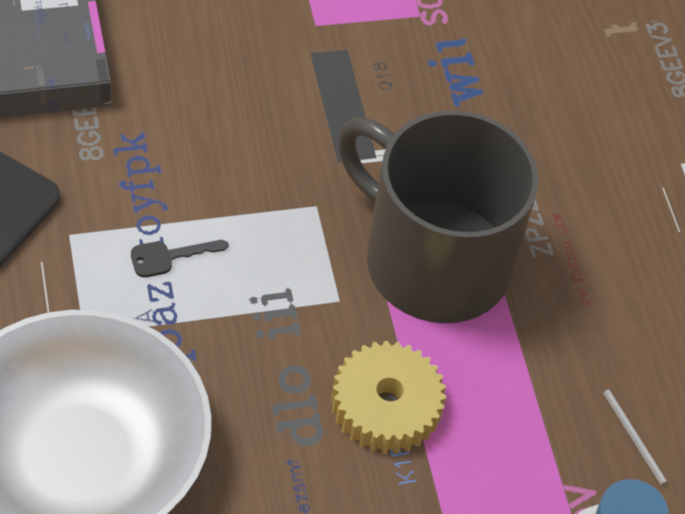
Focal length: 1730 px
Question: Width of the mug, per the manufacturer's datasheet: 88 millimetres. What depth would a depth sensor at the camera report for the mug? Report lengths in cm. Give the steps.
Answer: Physical size = 8.8 cm (given)
Opposite edges: (372, 222), (530, 210)
Apparent size = sqrt((530 - 372)^2 + (222 - 210)^2) = 158 px
Depth = focal length * physical size / apparent size = 1730 * 8.8 / 158 = 96.4 cm
